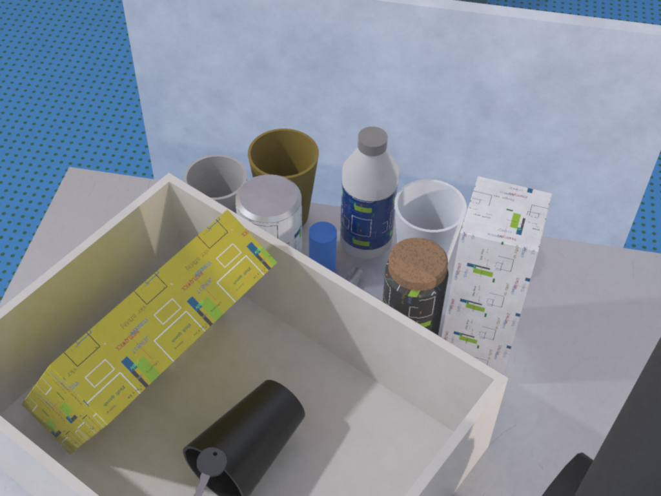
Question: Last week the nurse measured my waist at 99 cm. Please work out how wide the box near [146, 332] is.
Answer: 6.5 cm

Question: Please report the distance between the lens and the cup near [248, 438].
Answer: 84.1 cm

